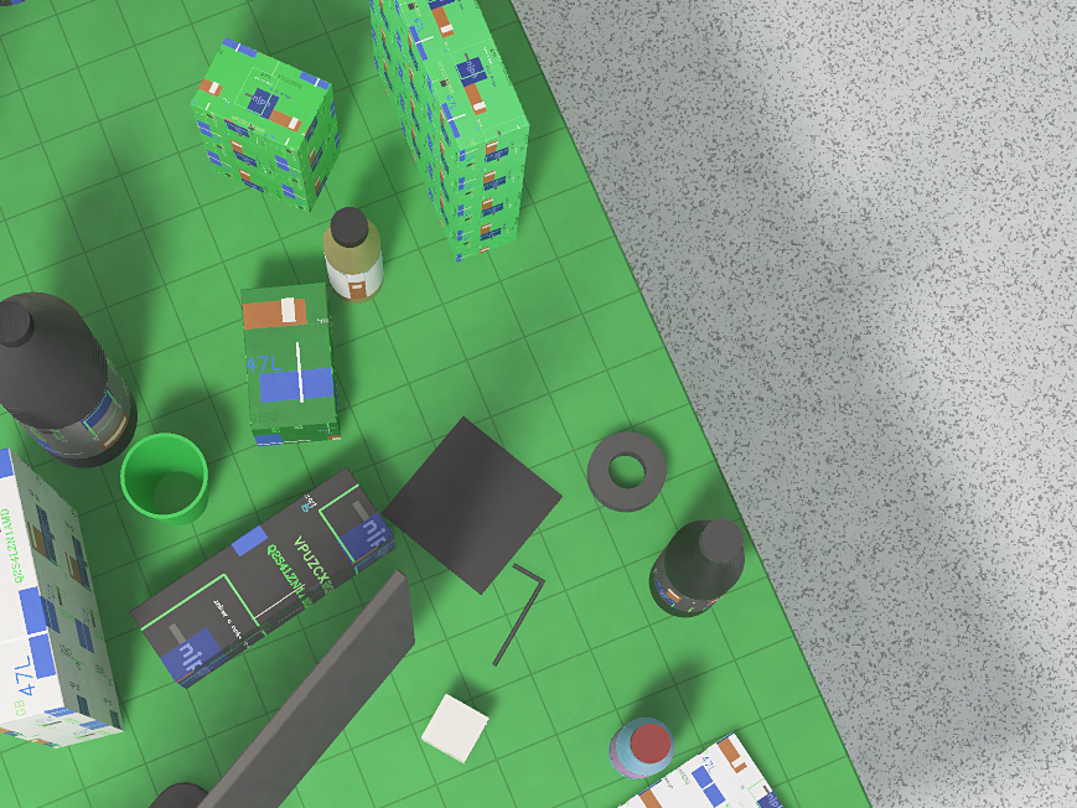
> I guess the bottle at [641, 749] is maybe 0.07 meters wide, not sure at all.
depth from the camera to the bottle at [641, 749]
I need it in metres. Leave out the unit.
1.52
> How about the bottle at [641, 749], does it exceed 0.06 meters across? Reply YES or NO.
NO
